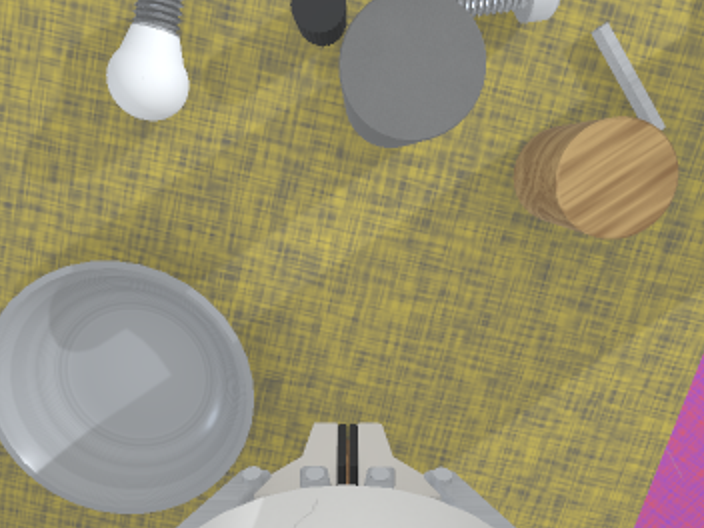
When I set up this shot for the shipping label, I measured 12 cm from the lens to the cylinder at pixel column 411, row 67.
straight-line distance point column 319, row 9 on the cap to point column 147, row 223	11.4 cm
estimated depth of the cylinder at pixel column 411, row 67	12 cm
